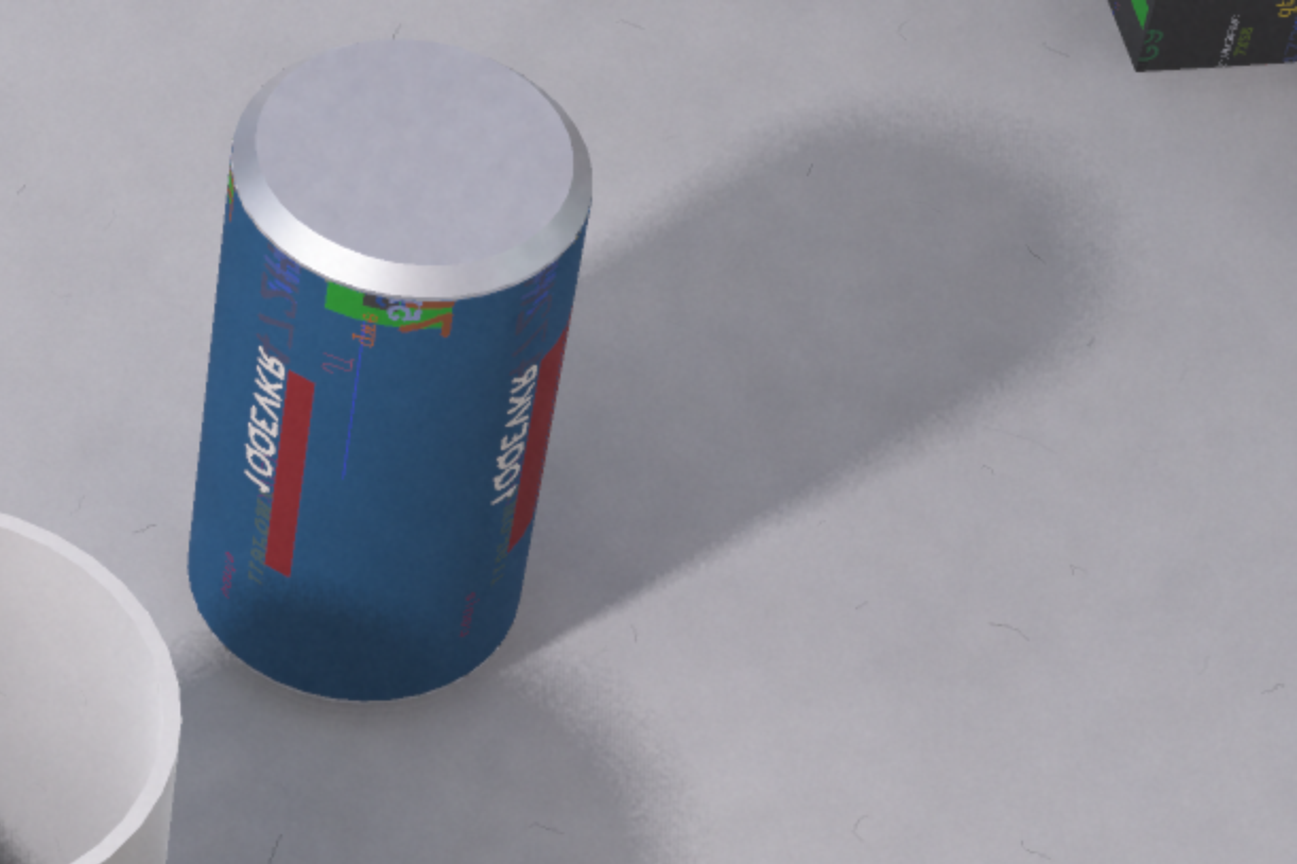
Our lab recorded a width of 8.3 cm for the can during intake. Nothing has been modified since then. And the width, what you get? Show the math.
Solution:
Physical size: about 8.3 cm (your figure)
There's nothing to calculate: the width is 8.3 cm.
